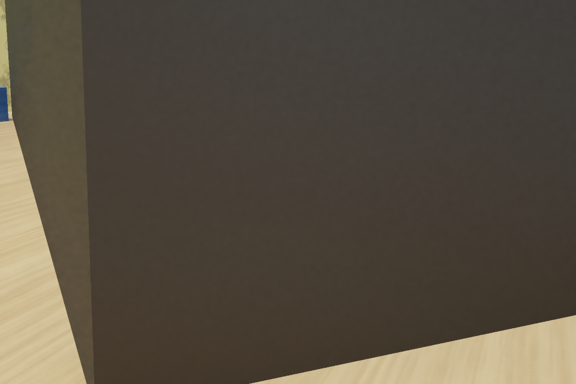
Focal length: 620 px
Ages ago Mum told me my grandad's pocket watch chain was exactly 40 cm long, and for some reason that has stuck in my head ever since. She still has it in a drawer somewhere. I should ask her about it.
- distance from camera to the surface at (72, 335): 14.1 cm.
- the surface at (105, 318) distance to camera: 10.8 cm.
